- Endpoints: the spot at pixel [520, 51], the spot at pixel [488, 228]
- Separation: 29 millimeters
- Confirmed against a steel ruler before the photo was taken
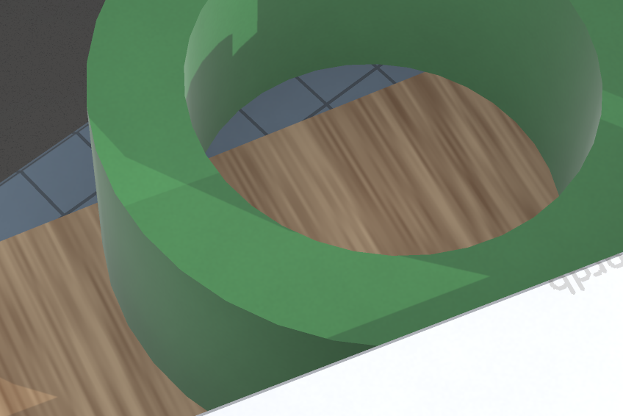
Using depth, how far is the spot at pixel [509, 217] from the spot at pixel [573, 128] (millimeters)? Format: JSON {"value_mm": 20}
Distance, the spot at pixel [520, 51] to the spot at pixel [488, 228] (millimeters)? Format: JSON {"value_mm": 29}
